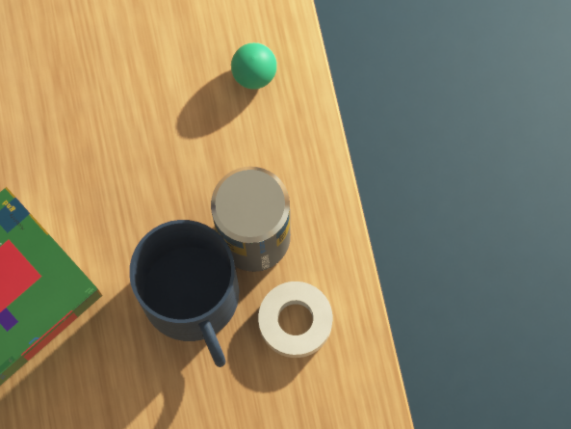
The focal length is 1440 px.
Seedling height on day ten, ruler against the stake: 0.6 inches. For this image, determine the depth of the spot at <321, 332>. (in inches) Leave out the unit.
50

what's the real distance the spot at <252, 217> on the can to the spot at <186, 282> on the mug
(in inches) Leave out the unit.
5

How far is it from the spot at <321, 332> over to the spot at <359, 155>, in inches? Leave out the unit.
35

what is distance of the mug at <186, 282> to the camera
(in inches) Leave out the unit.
51

